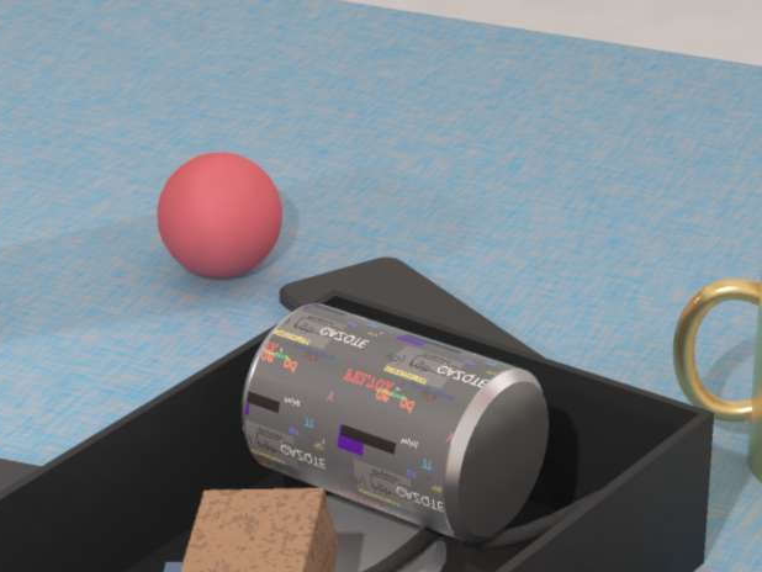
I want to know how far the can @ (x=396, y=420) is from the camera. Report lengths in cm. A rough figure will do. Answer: 107
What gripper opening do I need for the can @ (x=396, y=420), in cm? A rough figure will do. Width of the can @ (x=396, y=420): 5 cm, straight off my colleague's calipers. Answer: 5
